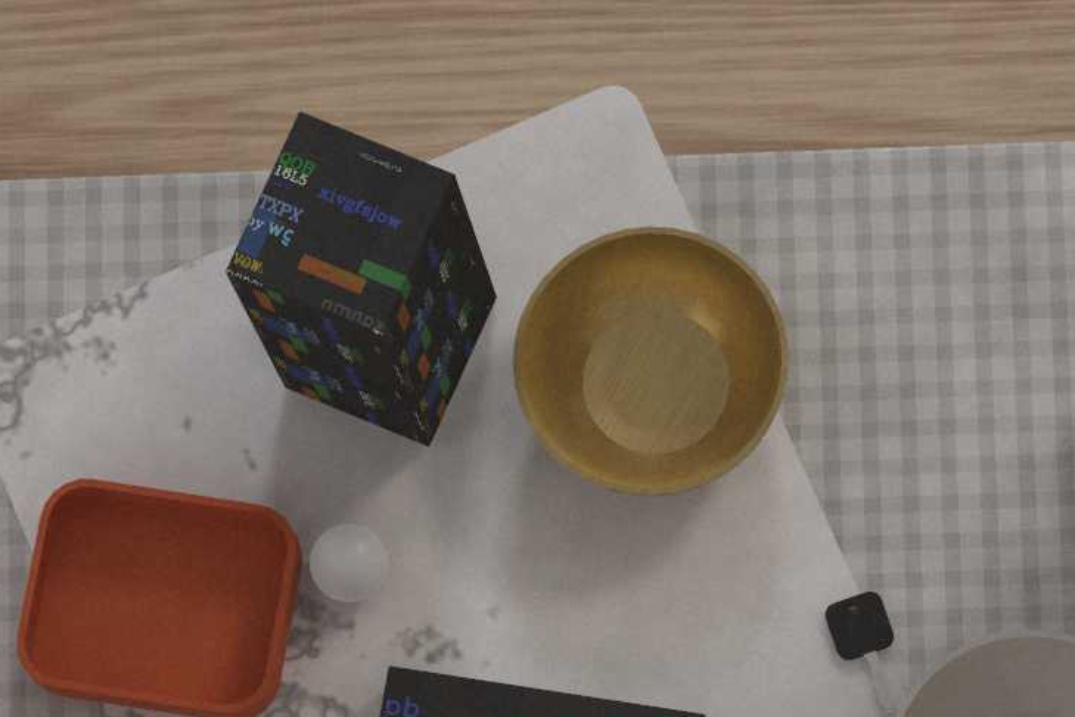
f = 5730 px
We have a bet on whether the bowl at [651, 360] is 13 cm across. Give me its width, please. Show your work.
Depth ≈ 247.4 cm
Edge pixels: (513, 362), (788, 362)
Span in pixels = 788 − 513 = 275 px
Physical span = depth × span in pixels / focal length = 247.4 × 275 / 5730 = 11.9 cm
